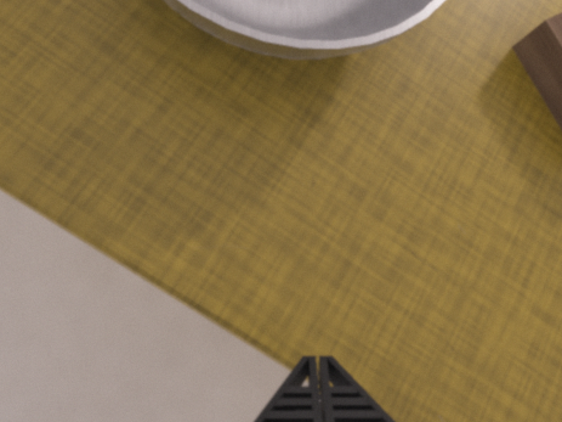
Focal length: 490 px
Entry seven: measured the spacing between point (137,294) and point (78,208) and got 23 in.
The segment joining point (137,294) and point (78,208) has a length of 23 in.
